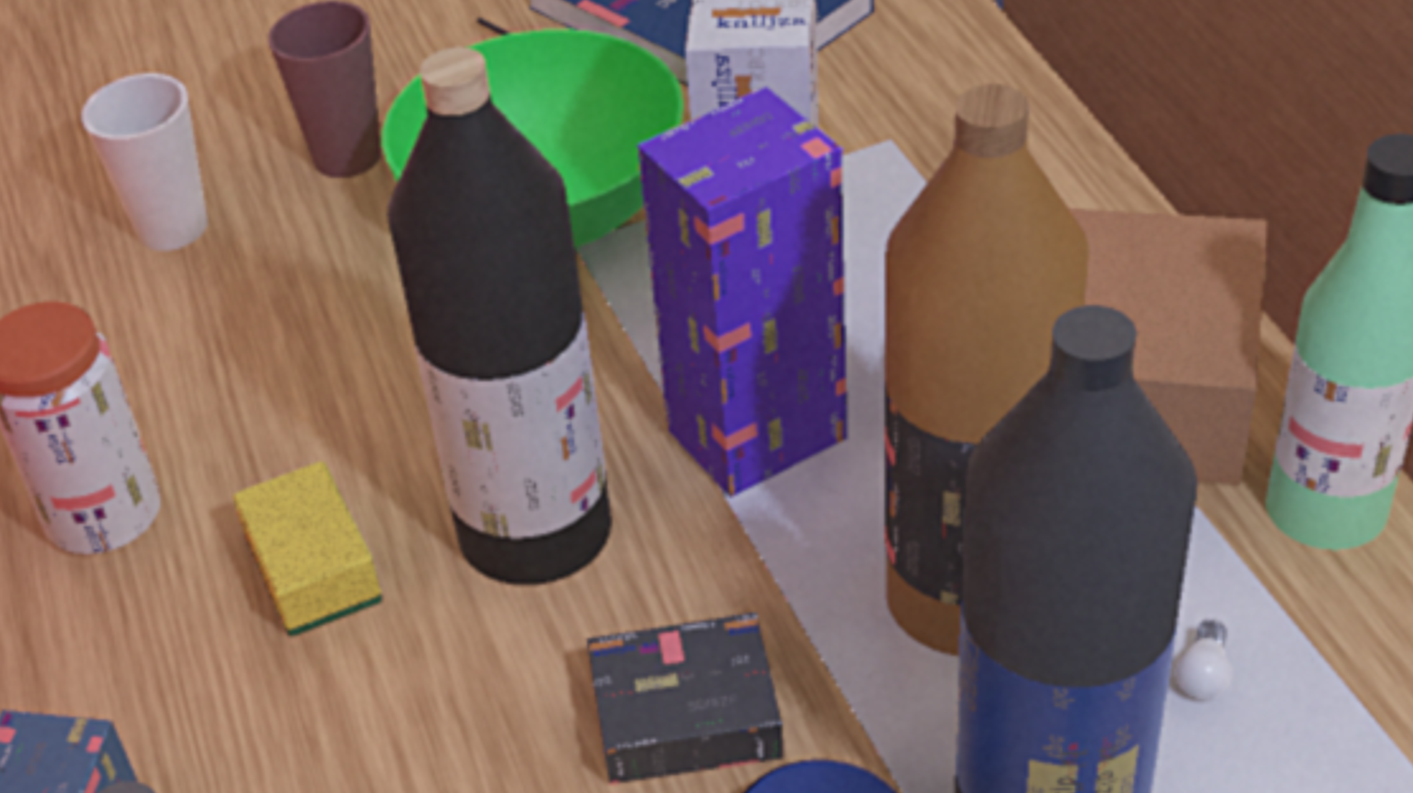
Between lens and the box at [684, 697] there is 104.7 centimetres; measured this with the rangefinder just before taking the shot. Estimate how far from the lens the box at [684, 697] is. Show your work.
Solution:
Depth = 104.7 cm (from the question)
No estimate is needed, so the answer is 104.7 cm.
